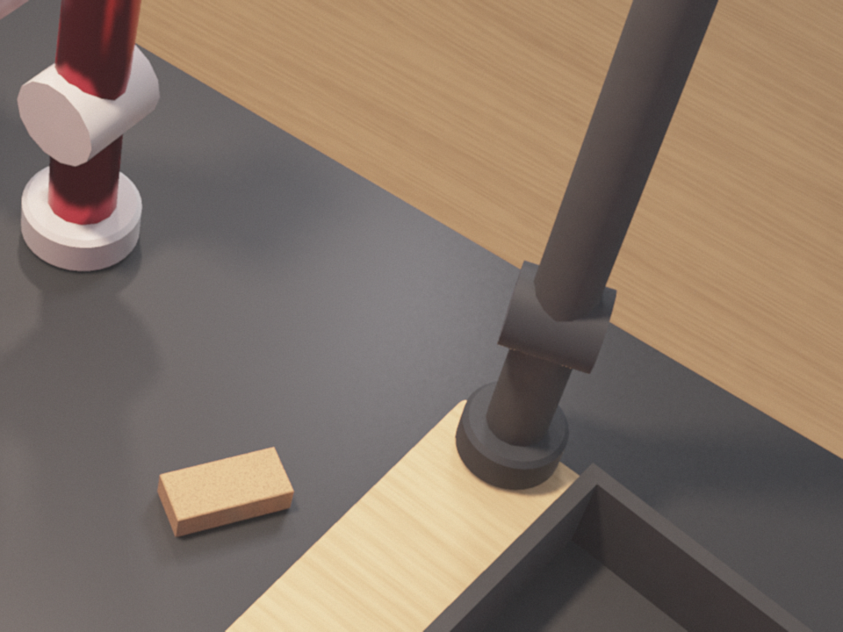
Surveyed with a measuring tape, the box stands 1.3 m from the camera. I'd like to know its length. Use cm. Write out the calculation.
Distance = 130.0 cm (your figure)
Edges: (163, 507), (286, 475)
Size in the image = √((286 - 163)² + (507 - 475)²) = 127 px
Focal length ≈ 1830 px
Actual size = distance · size in the image / focal length = 130.0 · 127 / 1830 = 9.0 cm
